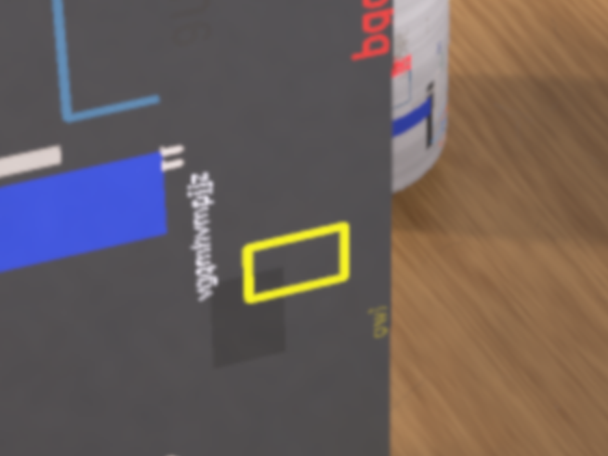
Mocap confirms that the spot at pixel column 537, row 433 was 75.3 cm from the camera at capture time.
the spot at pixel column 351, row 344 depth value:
64.3 cm
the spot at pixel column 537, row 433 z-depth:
75.3 cm
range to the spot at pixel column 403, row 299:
79.2 cm
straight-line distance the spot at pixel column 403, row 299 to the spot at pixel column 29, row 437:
18.6 cm
